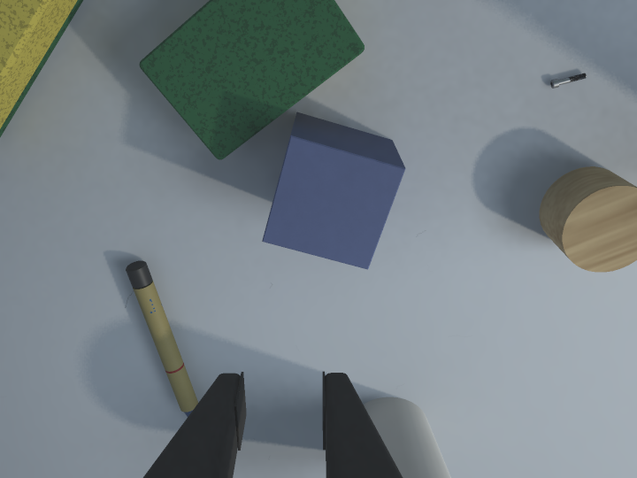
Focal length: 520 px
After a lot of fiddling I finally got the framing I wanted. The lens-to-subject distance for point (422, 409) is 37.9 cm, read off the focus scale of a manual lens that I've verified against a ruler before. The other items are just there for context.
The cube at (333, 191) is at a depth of 25.1 cm.
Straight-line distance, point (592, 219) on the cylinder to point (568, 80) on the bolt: 7.5 cm.
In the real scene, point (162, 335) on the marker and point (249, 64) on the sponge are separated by 18.5 cm, point to point.
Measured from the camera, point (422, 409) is 37.9 cm away.
